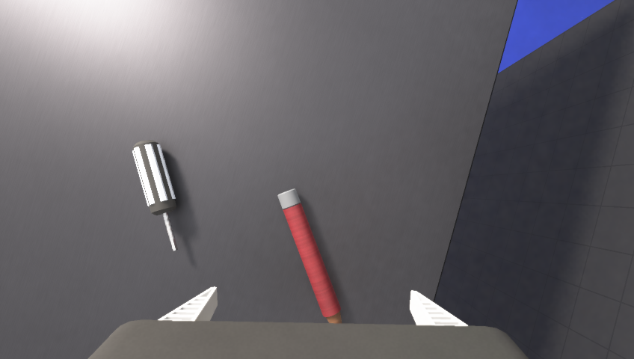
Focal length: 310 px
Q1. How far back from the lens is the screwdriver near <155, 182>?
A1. 27.4 centimeters

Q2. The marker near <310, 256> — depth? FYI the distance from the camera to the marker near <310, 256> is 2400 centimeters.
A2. 2400 centimeters can't be right. It looks like about 27.7 centimeters.

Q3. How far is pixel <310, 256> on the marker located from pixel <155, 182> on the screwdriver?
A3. 15 centimeters

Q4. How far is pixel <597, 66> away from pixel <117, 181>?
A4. 69 centimeters

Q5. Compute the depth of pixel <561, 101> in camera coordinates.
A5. 55.6 centimeters

